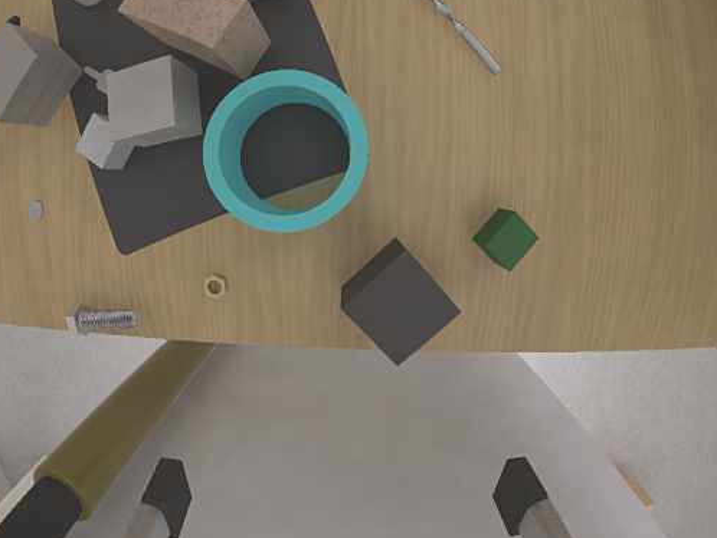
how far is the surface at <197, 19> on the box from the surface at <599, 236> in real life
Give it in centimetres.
Around 31.5 cm, point to point.
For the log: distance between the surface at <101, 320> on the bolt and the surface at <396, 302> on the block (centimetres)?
It's about 22.7 cm.
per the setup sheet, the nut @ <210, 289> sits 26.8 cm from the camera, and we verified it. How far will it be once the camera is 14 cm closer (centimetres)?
That would be 12.8 cm.
